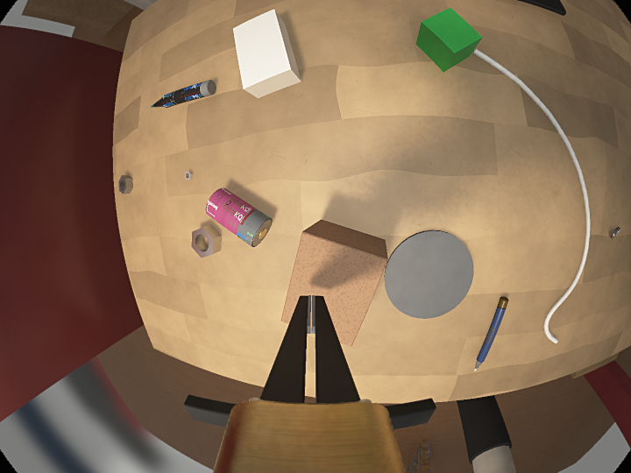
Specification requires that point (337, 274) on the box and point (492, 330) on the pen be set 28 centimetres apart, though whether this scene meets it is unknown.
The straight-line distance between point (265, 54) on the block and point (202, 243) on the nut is 21.5 centimetres.
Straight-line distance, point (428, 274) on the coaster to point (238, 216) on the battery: 18.5 centimetres.
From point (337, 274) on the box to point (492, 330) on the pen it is 19.1 centimetres.
